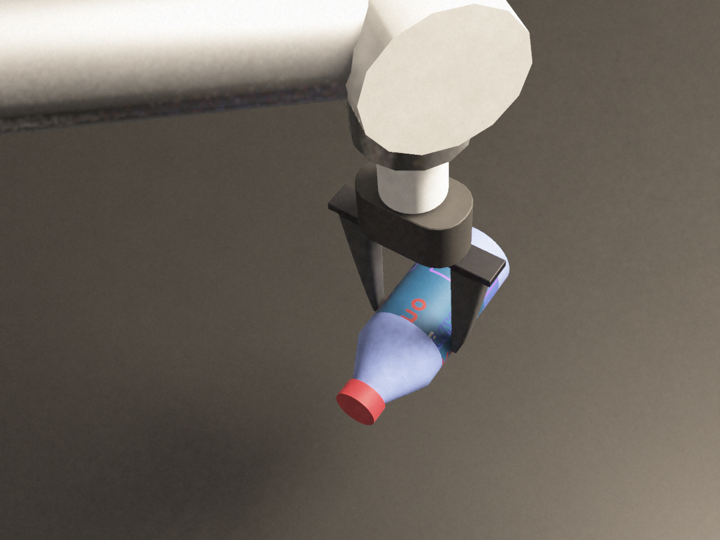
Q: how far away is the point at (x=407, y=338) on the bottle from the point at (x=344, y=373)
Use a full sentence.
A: A string stretched from the point at (x=407, y=338) on the bottle to the point at (x=344, y=373) would measure 11.4 in.
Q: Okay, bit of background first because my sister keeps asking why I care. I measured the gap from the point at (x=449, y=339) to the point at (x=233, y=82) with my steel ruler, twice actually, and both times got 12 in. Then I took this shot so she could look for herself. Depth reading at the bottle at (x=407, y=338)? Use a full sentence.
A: Along the camera's viewing axis, the bottle at (x=407, y=338) is 27.6 in out.
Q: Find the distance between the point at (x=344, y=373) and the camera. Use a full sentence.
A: The distance from the camera to the point at (x=344, y=373) is 38.9 in.
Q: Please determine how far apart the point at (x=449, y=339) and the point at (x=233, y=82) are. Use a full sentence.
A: Measured in 3D, the distance from the point at (x=449, y=339) to the point at (x=233, y=82) is 12 in.
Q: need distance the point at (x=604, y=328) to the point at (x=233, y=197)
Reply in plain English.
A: Straight-line distance, the point at (x=604, y=328) to the point at (x=233, y=197): 16 in.
